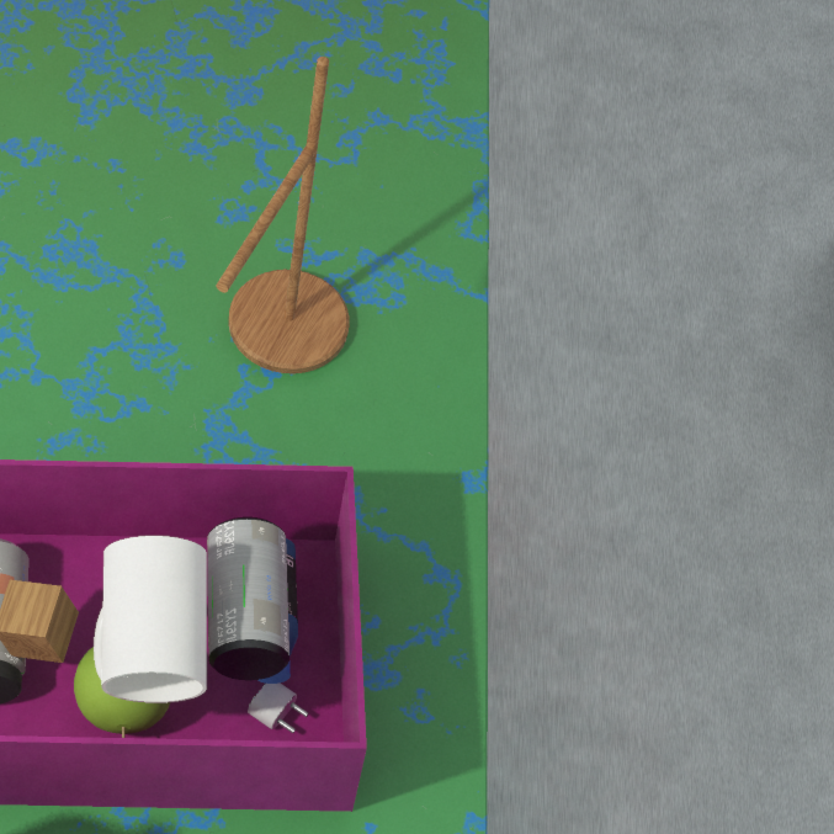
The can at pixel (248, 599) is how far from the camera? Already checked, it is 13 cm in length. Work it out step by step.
Actual size = 13.0 cm (as stated)
Edges: (247, 517), (249, 679)
Apparent size = sqrt((249 - 247)^2 + (679 - 517)^2) = 162 px
Focal length ≈ 2700 px
Depth = focal length * actual size / apparent size = 2700 * 13.0 / 162 = 216.7 cm
